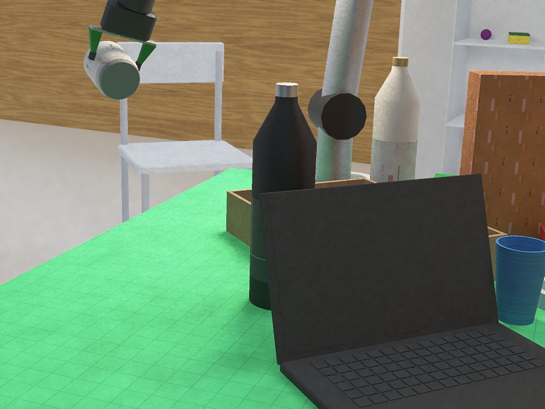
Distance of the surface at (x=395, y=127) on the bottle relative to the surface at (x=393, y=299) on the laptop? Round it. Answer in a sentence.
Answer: The segment joining the surface at (x=393, y=299) on the laptop and the surface at (x=395, y=127) on the bottle has a length of 0.59 m.
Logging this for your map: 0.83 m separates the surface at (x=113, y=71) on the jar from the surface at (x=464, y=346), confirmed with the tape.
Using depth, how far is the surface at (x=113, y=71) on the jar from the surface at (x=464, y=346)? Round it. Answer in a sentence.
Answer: Measured in 3D, the distance from the surface at (x=113, y=71) on the jar to the surface at (x=464, y=346) is 0.83 m.
